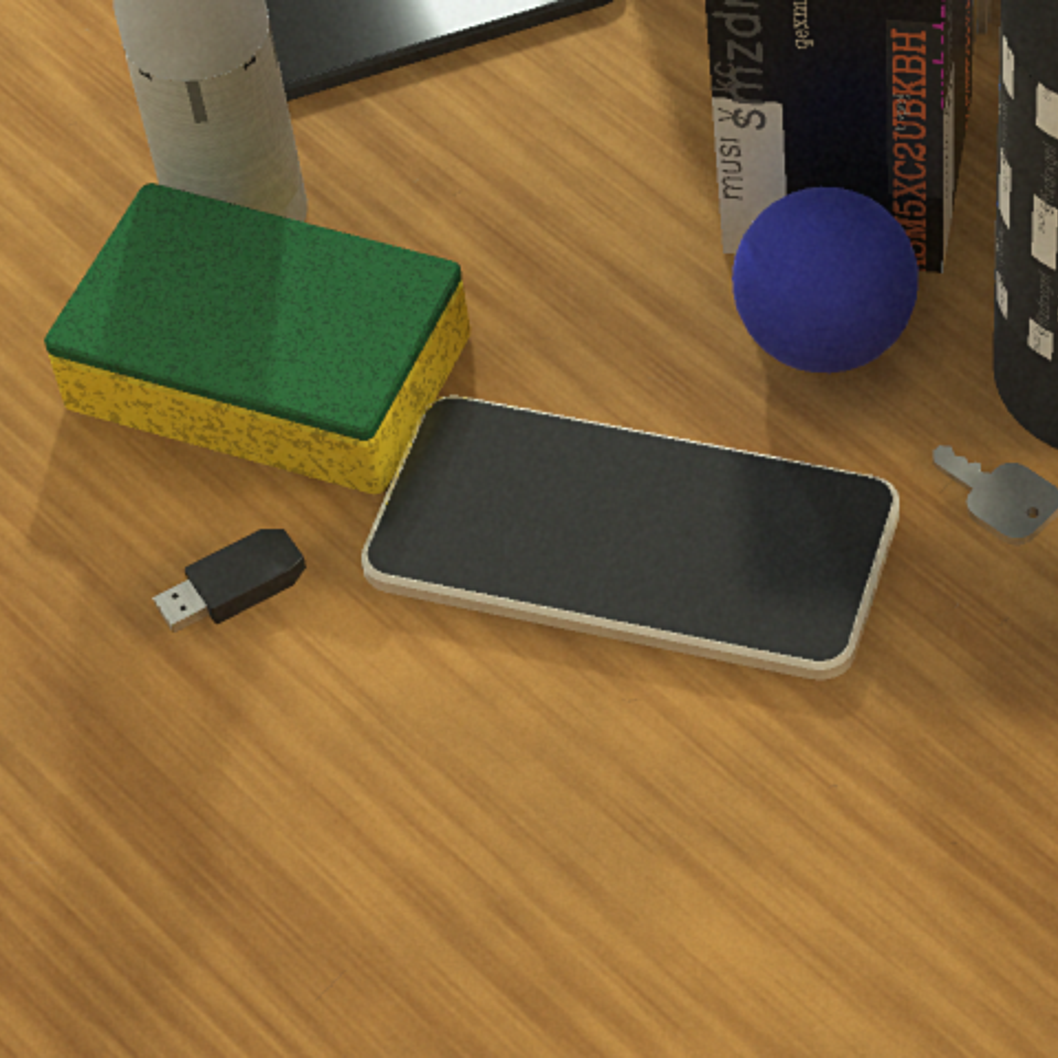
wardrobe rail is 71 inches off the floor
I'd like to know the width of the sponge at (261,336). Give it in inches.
3 inches
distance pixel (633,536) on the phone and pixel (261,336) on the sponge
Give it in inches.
5.1 inches
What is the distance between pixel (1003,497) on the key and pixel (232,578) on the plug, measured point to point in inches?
9 inches
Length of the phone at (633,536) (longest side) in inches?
5.9 inches
